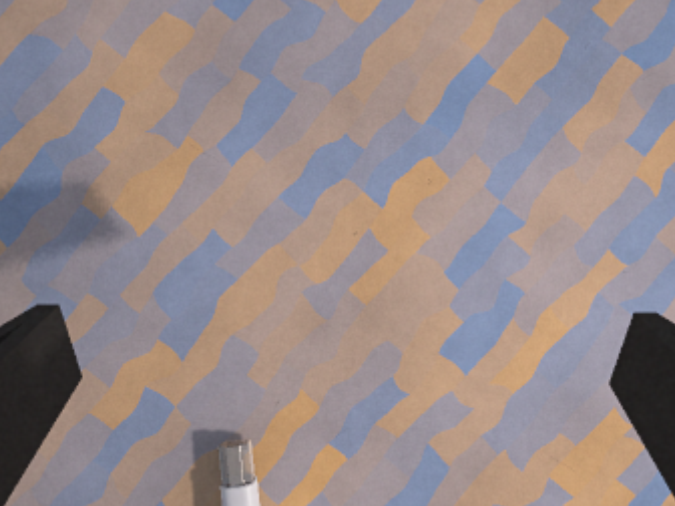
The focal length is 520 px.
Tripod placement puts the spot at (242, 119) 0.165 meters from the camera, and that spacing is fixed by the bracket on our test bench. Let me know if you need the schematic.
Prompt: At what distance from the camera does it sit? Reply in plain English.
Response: Based on your figure, 0.165 meters.

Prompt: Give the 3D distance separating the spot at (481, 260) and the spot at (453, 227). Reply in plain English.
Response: Straight line: 0.014 meters.

